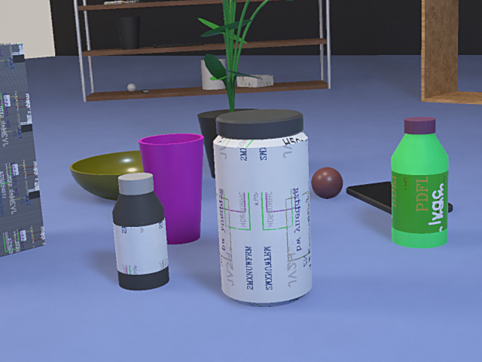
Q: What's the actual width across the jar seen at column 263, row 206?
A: 7.3 centimeters
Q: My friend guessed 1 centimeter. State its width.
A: 7.3 centimeters
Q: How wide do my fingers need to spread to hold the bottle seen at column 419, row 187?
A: 5.3 centimeters
